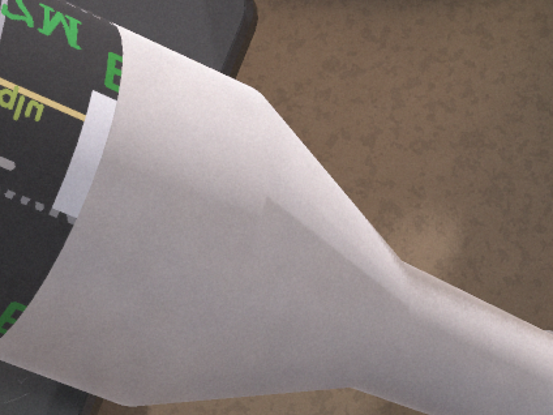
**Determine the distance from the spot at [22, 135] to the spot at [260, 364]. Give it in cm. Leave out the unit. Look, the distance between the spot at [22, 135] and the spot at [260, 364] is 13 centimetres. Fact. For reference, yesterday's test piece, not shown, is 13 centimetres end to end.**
13

